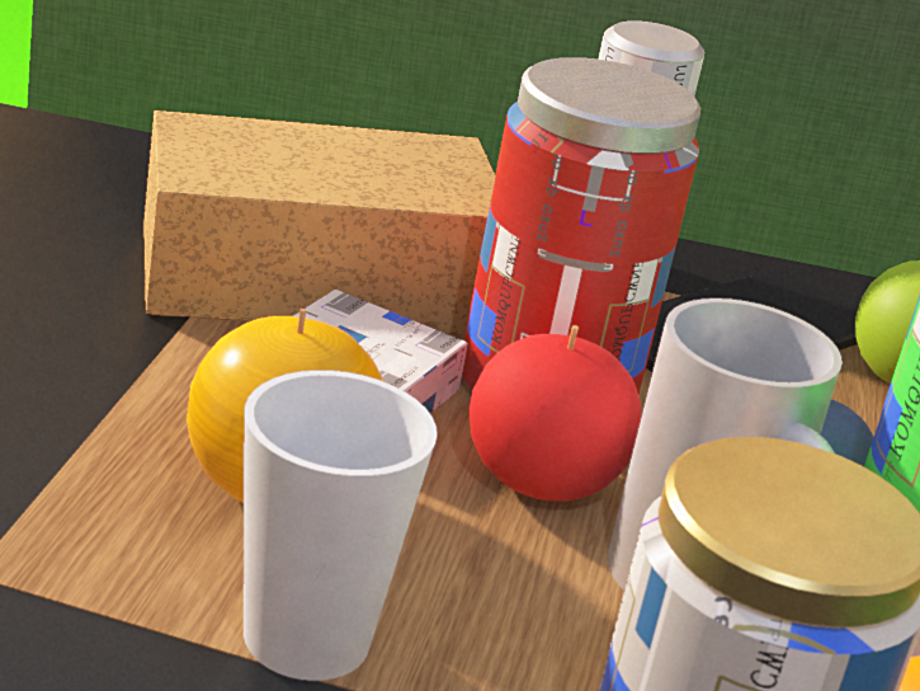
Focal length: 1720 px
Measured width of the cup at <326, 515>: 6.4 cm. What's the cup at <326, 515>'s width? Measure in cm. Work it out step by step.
Real size ≈ 6.4 cm, as given
Answer: 6.4 cm
